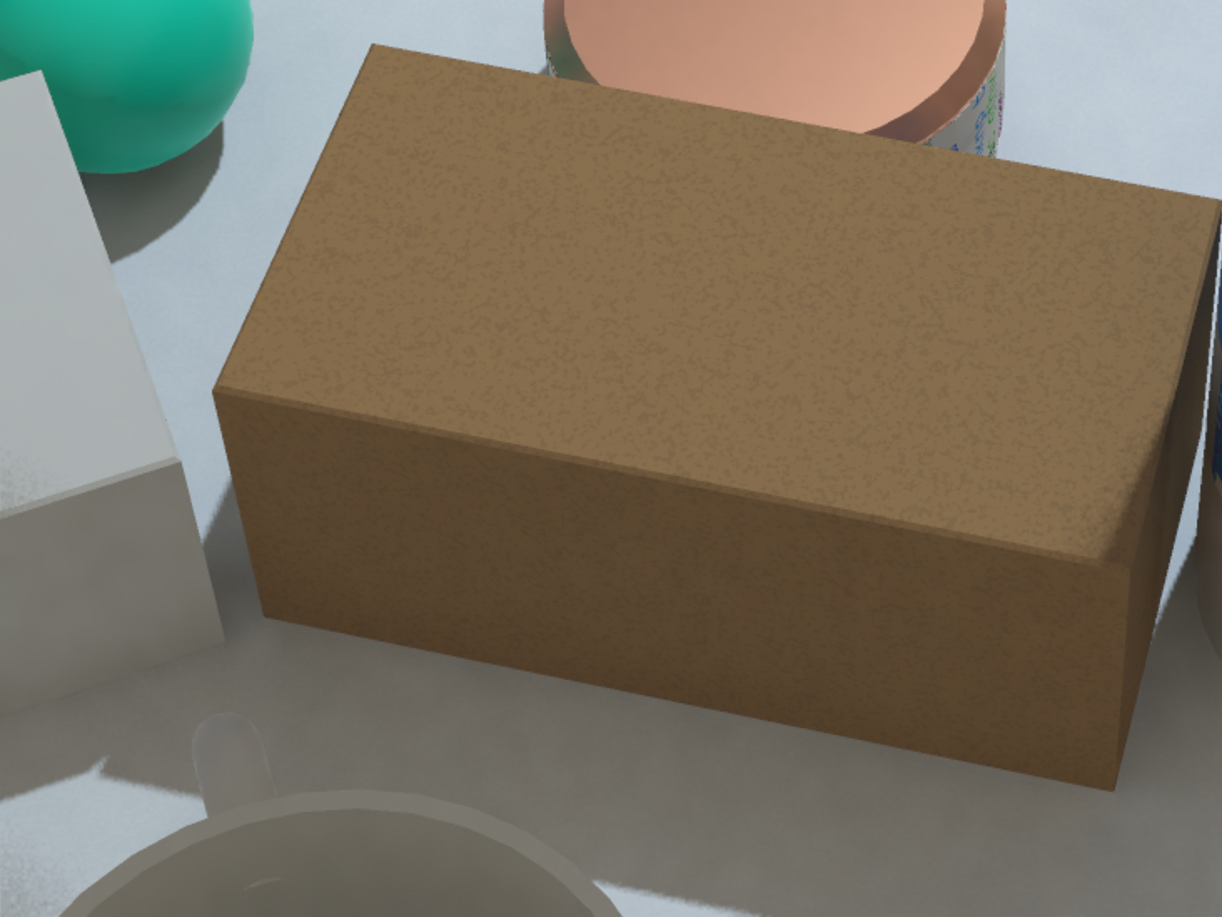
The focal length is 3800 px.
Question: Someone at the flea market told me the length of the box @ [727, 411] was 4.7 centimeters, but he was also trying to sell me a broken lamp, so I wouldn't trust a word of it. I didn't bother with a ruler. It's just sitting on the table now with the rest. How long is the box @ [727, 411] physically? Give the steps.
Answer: Distance ≈ 61.8 cm
Opposite edges: (251, 307), (1183, 499)
Size in pixels = sqrt((1183 - 251)^2 + (499 - 307)^2) = 952 px
Physical size = distance * size in pixels / focal length = 61.8 * 952 / 3800 = 15.5 cm
